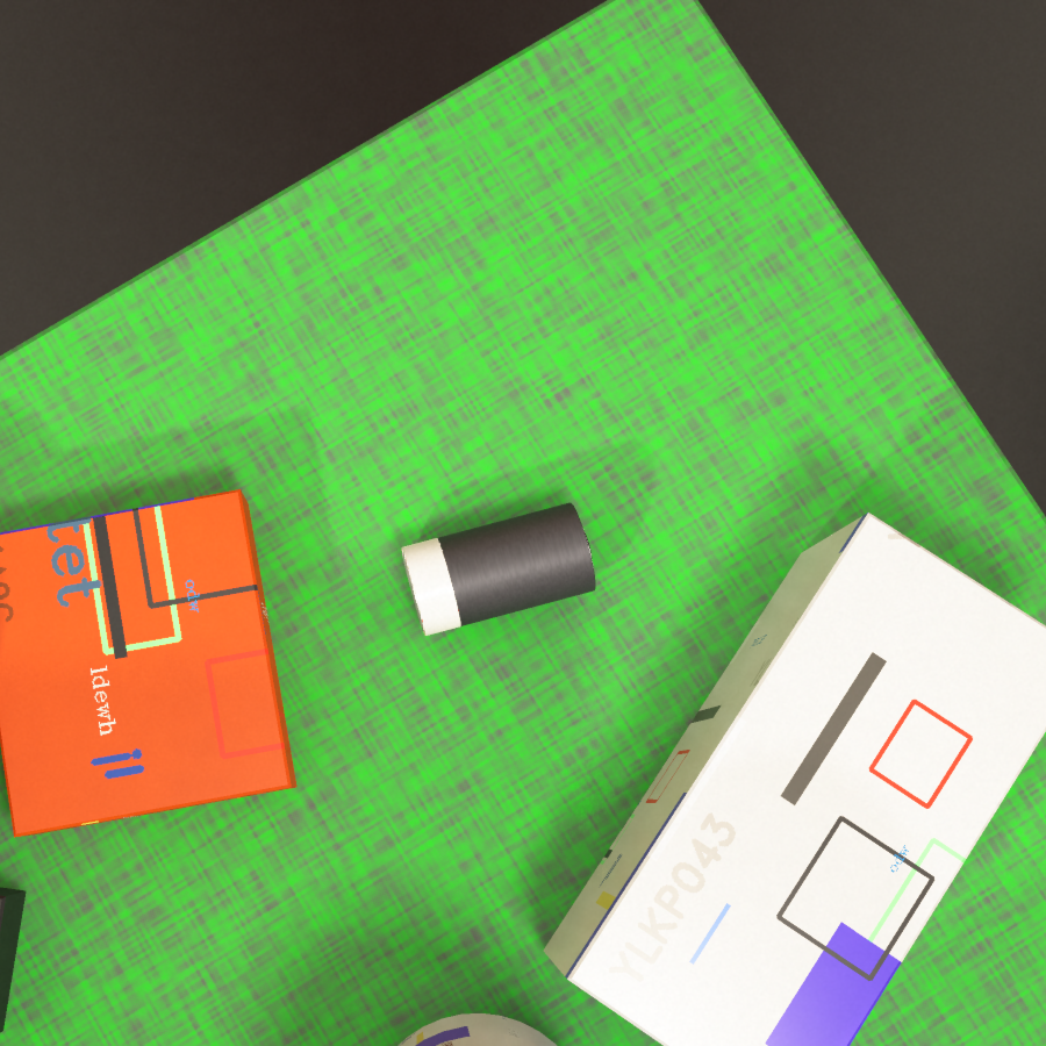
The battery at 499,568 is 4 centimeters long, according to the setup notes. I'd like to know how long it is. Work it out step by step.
True size = 4.0 cm (from the question)
No estimate is needed, so the answer is 4.0 cm.
